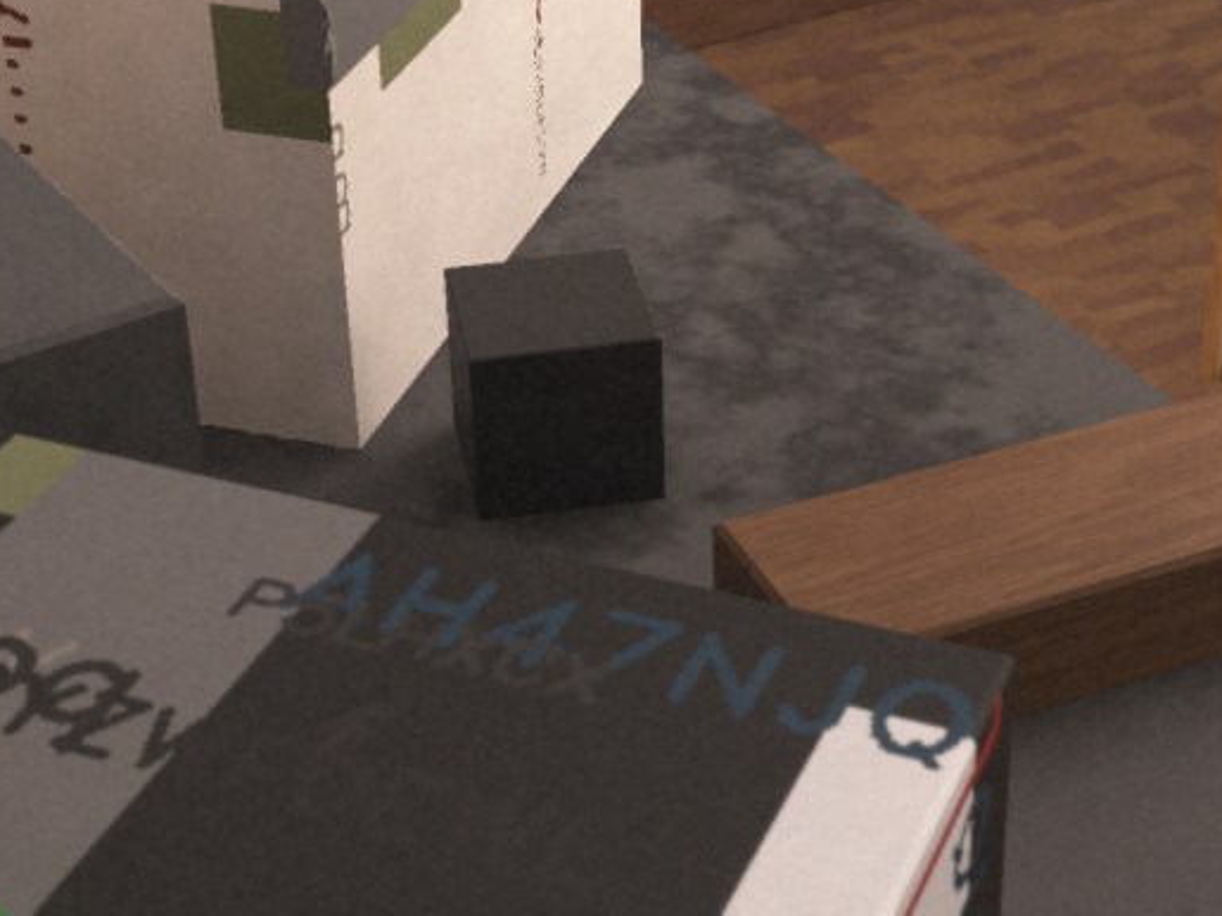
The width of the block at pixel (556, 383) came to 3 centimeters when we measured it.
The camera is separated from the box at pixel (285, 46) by 36.5 centimeters.
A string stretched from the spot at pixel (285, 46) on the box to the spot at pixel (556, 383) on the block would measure 5.8 centimeters.
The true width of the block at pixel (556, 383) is 3 centimeters.
